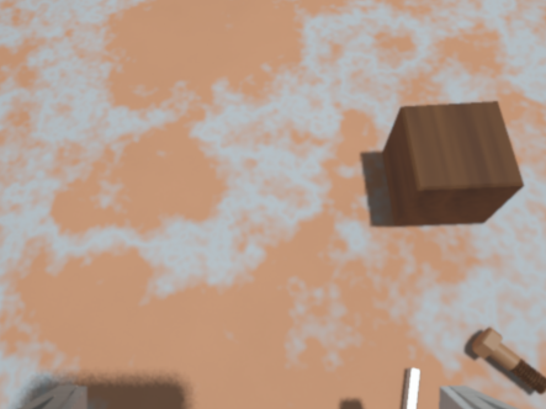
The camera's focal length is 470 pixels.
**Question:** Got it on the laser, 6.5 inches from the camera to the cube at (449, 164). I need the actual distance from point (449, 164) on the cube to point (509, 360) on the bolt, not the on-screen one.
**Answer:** 2.7 inches

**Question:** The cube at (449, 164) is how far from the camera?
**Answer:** 6.5 inches

